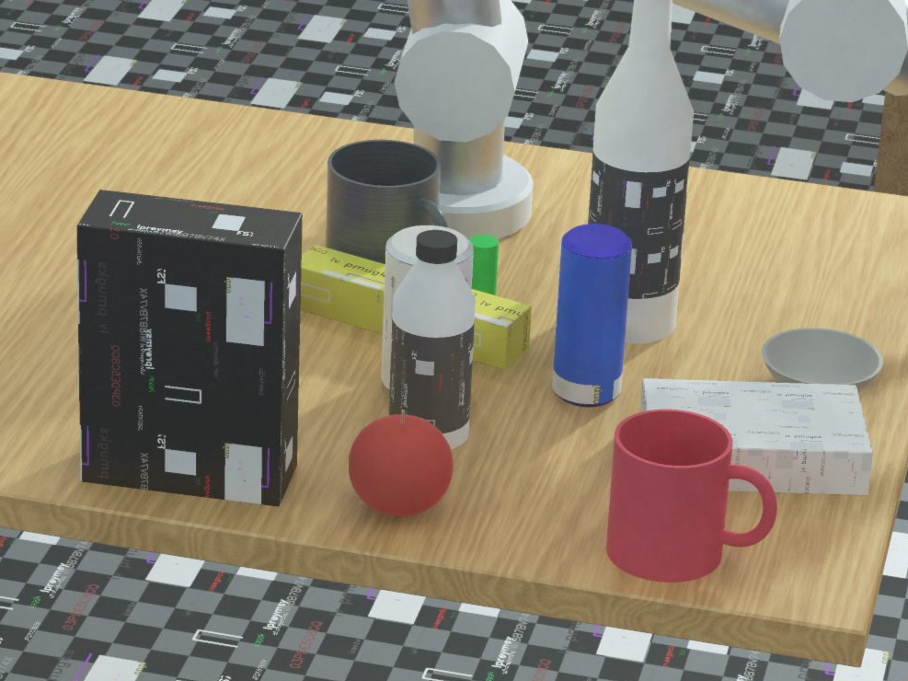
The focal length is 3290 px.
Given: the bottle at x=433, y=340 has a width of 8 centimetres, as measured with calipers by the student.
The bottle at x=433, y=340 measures 8 centimetres across.
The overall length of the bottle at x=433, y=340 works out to 19 centimetres.
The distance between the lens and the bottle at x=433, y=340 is 323 centimetres.
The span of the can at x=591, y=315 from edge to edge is 7 centimetres.
